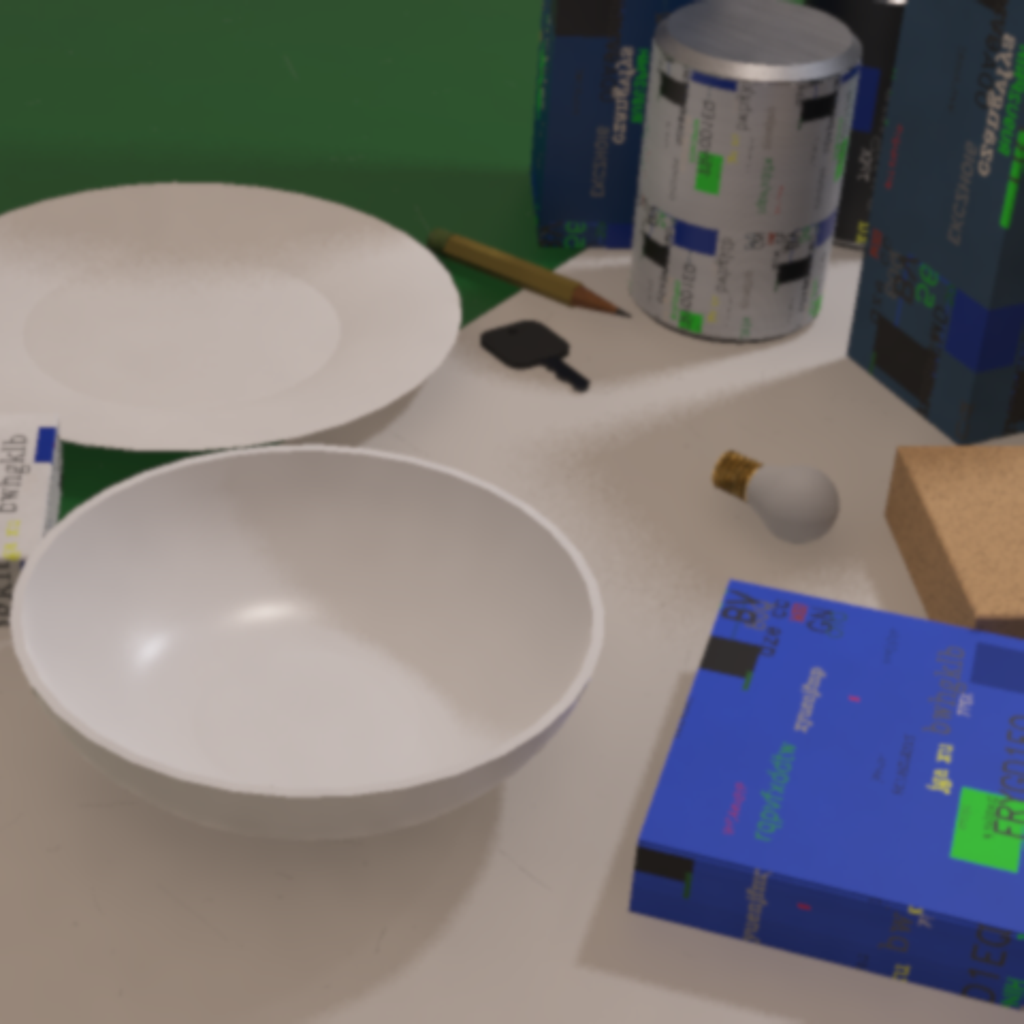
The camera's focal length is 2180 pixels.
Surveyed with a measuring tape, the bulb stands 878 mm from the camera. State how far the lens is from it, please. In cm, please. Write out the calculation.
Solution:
Distance ≈ 87.8 cm (as stated)
There's nothing to calculate: the depth is 87.8 cm.
